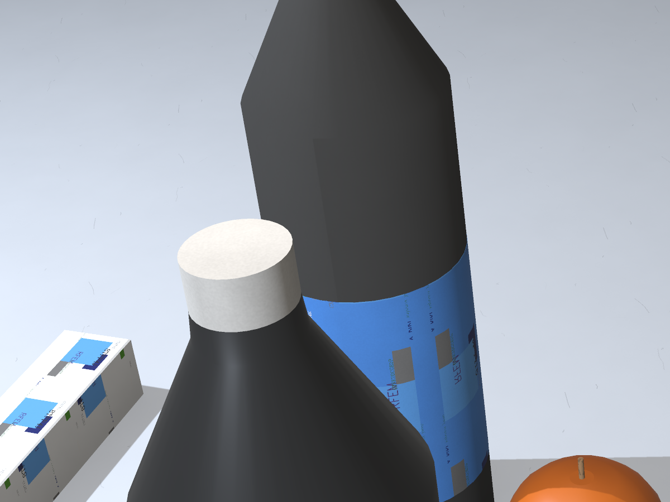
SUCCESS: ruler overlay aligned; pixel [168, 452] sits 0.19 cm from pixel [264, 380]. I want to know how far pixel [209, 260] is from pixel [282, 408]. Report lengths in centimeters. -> About 4.3 cm apart.
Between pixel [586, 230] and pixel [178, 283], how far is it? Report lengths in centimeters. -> Close to 25.5 cm.
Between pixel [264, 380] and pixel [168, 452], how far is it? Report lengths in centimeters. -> About 3.6 cm, going by the photo. Is 0.19 cm a typo?
